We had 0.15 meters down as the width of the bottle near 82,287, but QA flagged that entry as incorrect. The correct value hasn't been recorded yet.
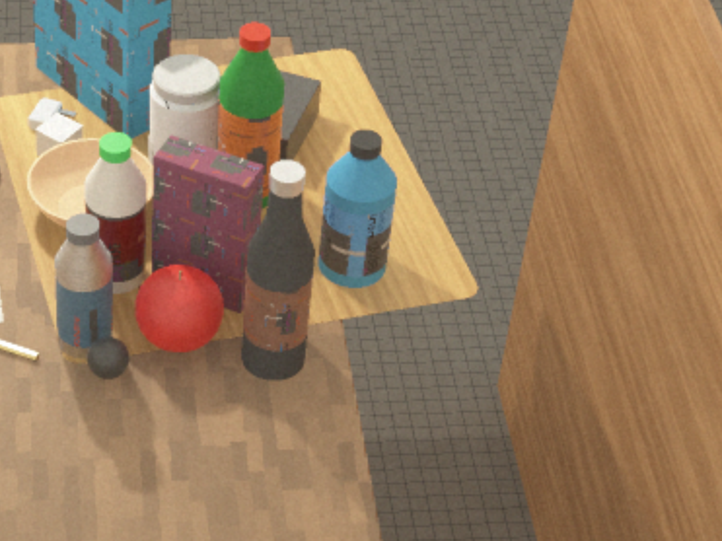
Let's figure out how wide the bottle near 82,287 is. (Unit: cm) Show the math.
Distance from the camera ≈ 170.4 cm
Edge pixels: (55, 286), (111, 286)
Apparent span = 111 - 55 = 56 px
Focal length ≈ 1870 px
Physical span = distance from the camera × apparent span / focal length = 170.4 × 56 / 1870 = 5.1 cm
